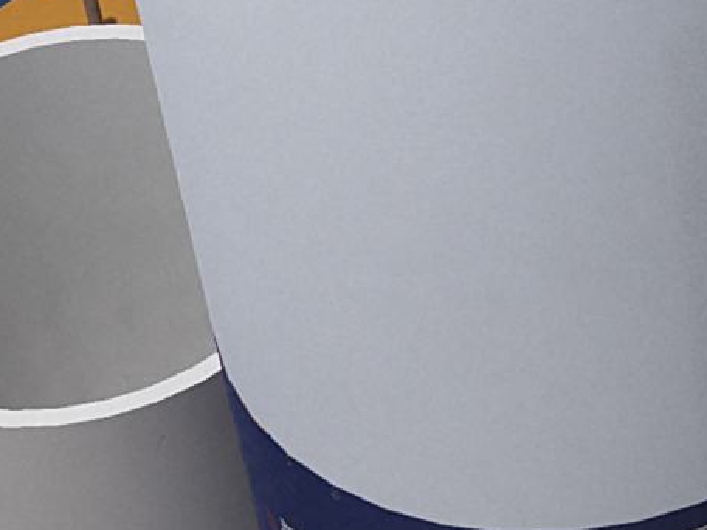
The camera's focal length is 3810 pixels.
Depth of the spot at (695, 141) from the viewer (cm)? 40.5
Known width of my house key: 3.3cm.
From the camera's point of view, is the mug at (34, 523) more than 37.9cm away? yes
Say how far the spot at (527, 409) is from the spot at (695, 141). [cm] 4.2
